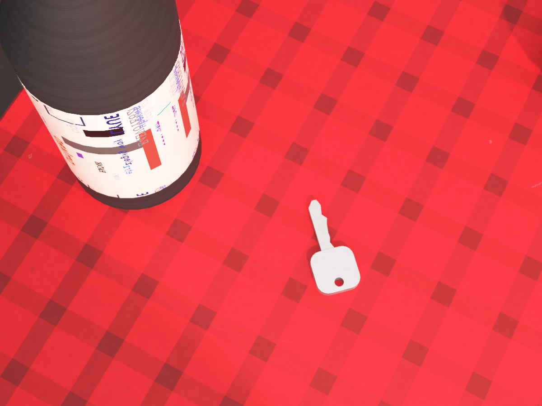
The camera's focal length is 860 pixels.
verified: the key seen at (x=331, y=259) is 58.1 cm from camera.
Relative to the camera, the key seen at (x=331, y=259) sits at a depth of 58.1 cm.
